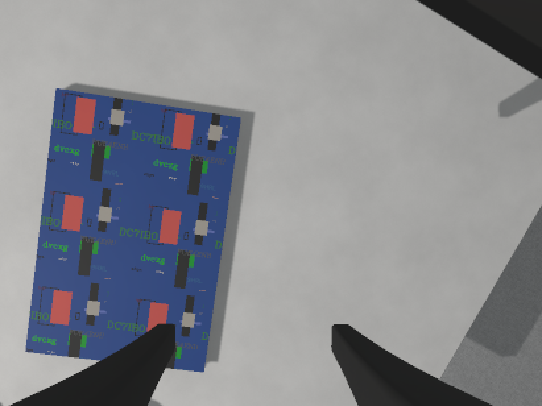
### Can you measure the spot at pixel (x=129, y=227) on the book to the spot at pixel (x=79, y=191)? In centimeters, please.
5.1

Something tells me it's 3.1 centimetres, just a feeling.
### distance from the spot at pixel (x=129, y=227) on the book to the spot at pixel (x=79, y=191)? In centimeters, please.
5.1

